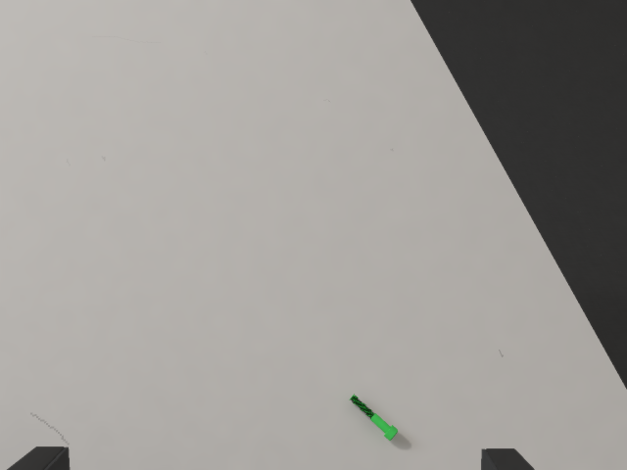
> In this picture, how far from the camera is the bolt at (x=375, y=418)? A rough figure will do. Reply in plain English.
18 centimetres from the camera.
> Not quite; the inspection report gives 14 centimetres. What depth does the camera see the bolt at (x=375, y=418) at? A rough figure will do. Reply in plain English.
That's given as 14 centimetres.
